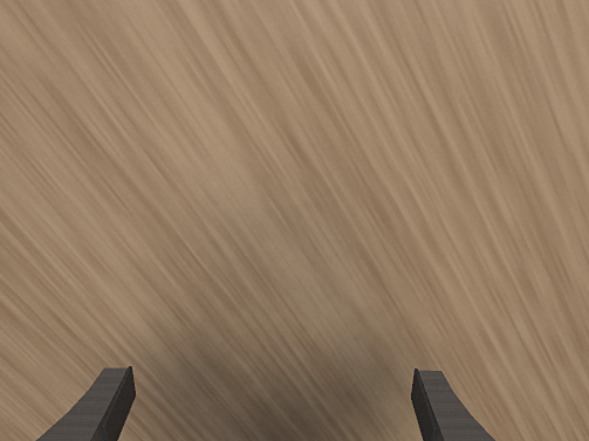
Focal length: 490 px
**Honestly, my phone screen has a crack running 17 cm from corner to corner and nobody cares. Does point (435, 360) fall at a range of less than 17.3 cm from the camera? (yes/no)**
no

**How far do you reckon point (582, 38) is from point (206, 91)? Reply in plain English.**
The distance is about 12.9 cm.

